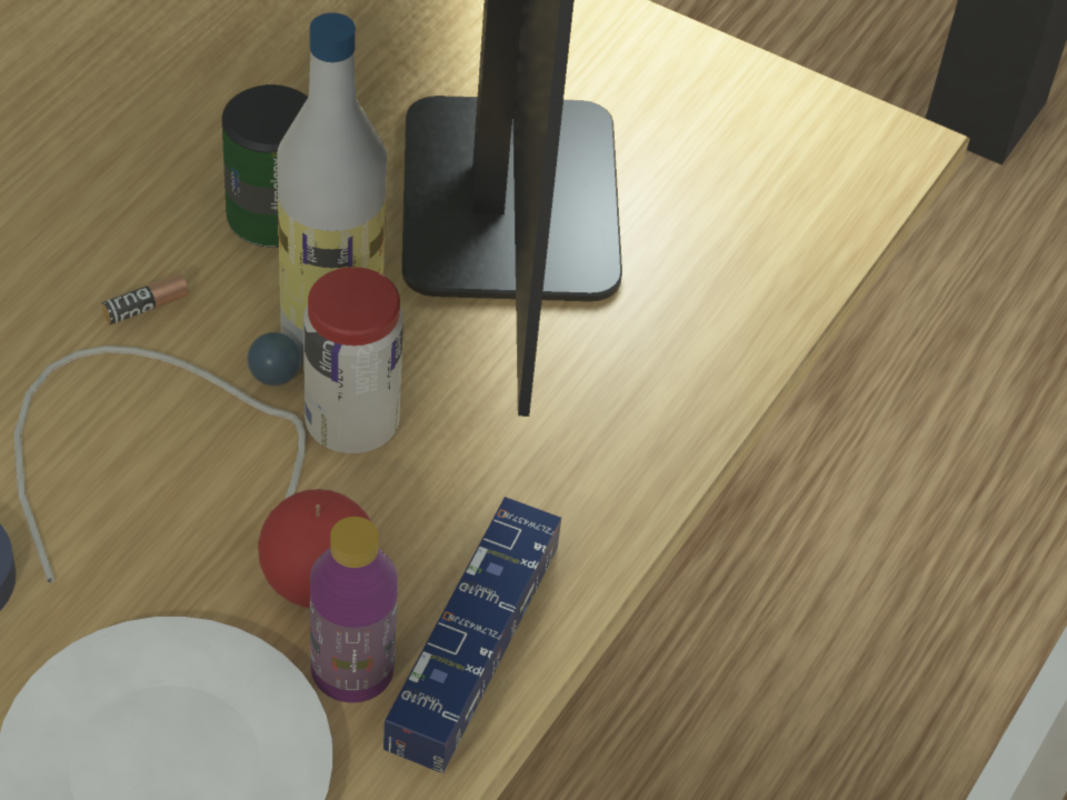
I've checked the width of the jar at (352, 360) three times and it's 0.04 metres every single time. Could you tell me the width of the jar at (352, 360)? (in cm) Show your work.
True span ~ 4.0 cm (your figure)
There's nothing to calculate: the width is 4.0 cm.
